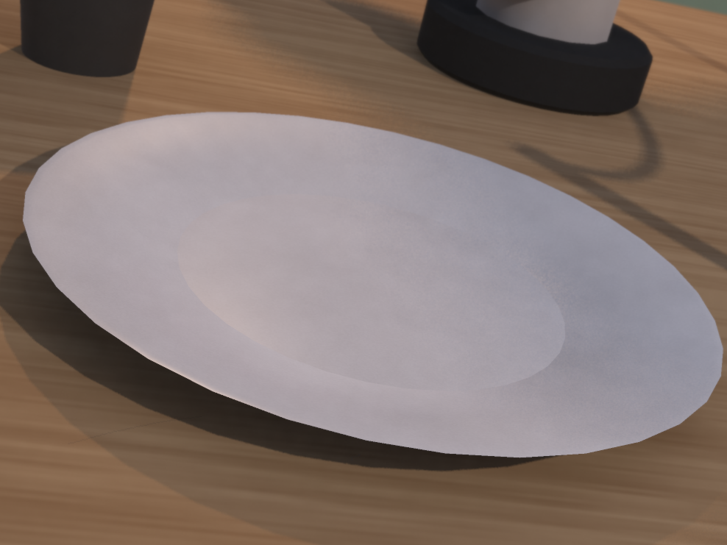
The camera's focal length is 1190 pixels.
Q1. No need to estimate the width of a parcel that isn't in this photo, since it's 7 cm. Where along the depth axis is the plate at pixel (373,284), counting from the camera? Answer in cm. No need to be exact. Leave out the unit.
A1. 43

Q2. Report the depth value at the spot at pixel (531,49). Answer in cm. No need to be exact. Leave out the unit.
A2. 67

